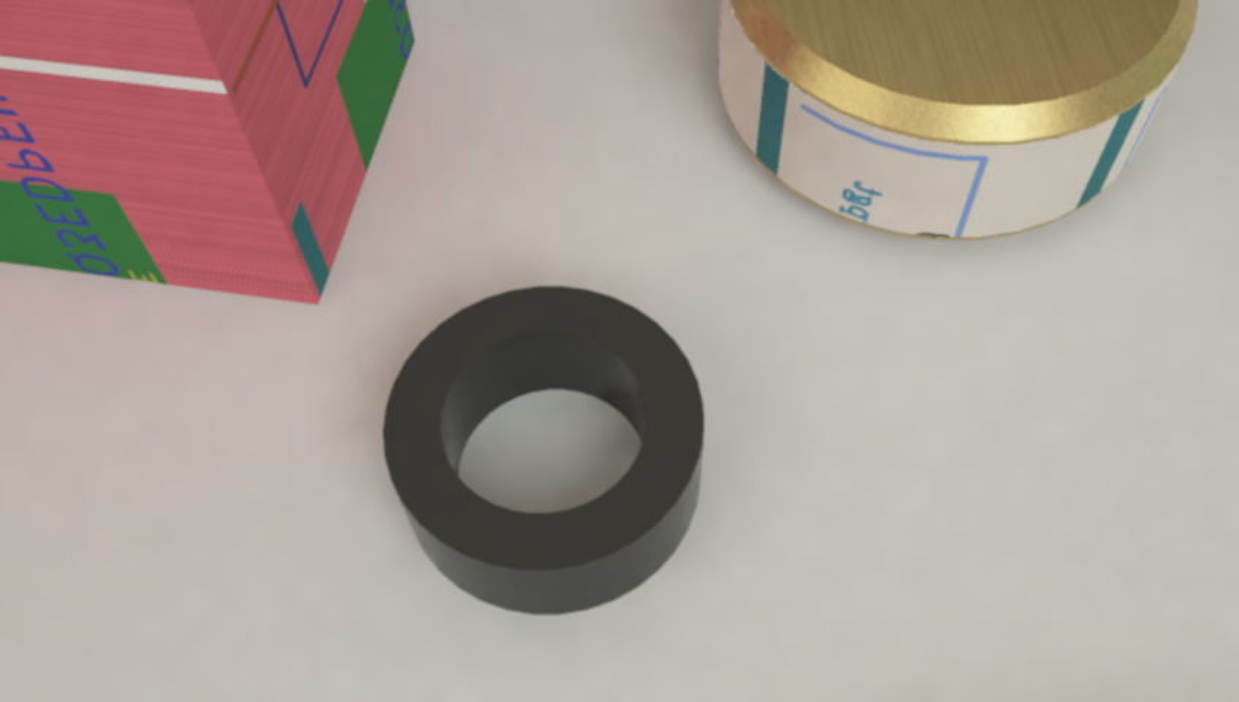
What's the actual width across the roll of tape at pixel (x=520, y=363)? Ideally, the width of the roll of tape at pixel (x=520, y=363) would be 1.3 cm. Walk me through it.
Distance ≈ 18.4 cm
Edge pixels: (384, 450), (702, 450)
Size in pixels = 702 - 384 = 318 px
Focal length ≈ 1200 px
Physical size = distance · size in pixels / focal length = 18.4 · 318 / 1200 = 4.9 cm
